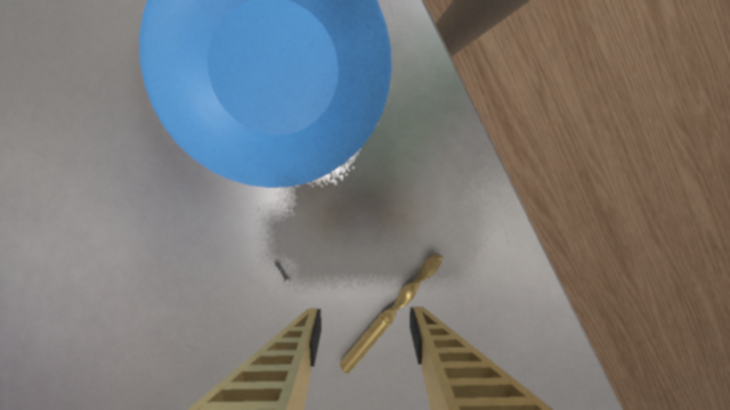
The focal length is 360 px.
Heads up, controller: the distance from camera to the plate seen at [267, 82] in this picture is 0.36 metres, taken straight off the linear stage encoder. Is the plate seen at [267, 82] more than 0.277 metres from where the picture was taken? Yes
